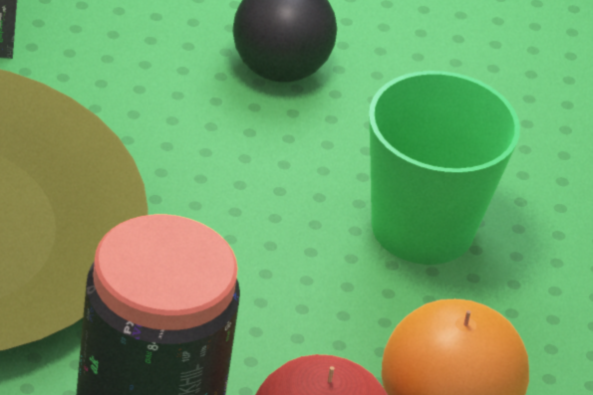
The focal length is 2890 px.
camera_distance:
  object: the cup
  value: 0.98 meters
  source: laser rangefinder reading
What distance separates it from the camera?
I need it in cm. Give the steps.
Depth: about 98.0 cm (as stated)
So the depth is 98.0 cm.
